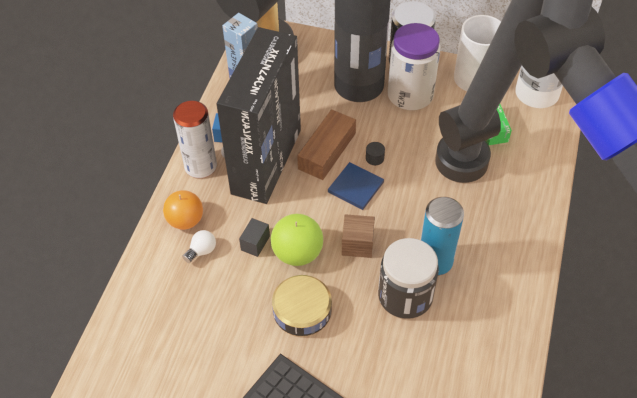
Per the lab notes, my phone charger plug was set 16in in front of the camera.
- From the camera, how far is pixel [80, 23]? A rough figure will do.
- 114in
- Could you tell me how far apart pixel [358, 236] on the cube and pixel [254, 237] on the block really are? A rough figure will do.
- 6in
